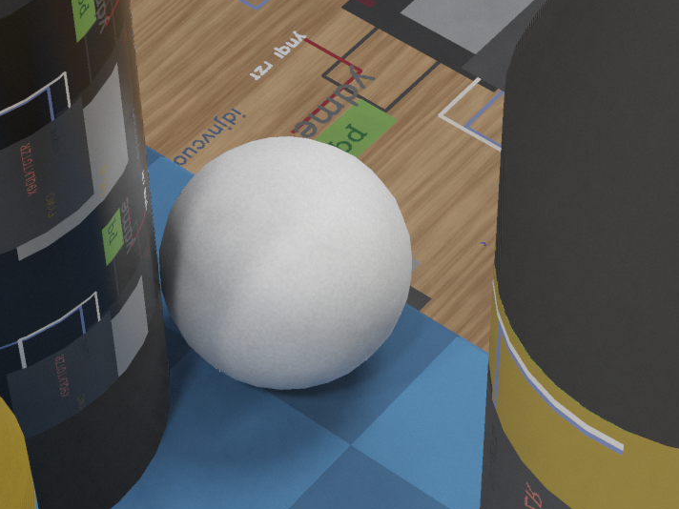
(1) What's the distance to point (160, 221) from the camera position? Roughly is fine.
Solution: 23 in
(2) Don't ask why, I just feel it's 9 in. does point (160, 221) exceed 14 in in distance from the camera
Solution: yes
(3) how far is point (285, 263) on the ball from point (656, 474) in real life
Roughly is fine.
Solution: 6 in
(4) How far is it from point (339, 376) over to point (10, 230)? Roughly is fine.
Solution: 4 in
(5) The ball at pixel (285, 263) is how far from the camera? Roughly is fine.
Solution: 20 in
